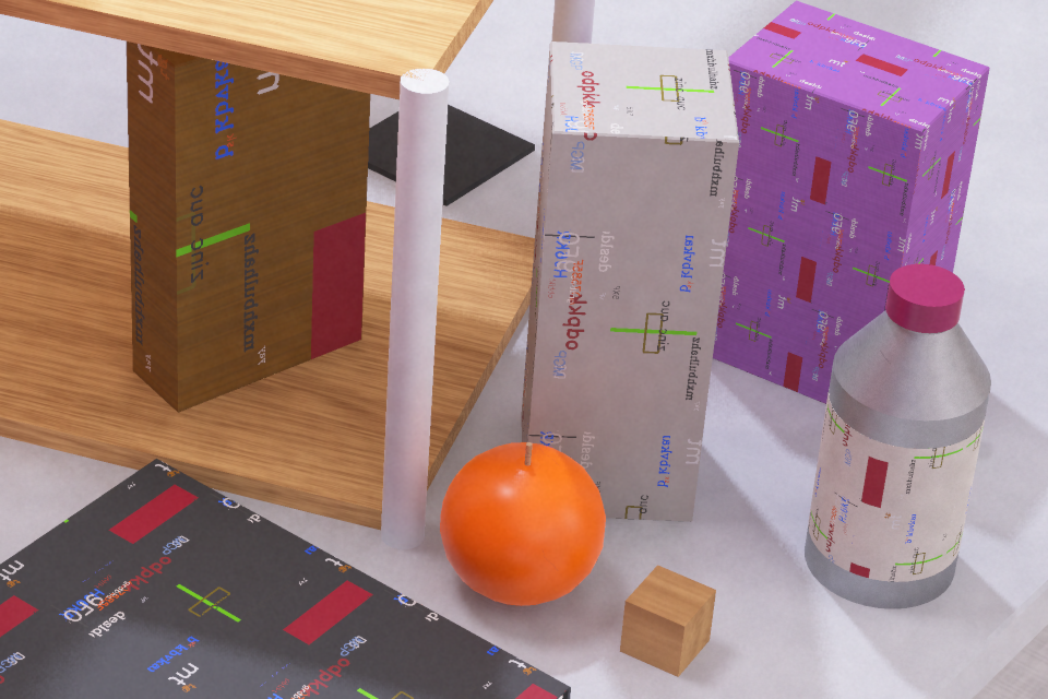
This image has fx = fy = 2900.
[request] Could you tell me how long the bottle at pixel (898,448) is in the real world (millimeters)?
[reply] 150 mm
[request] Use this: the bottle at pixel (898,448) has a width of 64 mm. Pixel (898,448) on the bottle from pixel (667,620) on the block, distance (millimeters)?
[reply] 117 mm
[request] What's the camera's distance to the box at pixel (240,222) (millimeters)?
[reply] 1247 mm
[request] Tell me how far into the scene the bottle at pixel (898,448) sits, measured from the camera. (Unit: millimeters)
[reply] 1172 mm
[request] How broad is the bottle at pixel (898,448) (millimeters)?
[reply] 64 mm
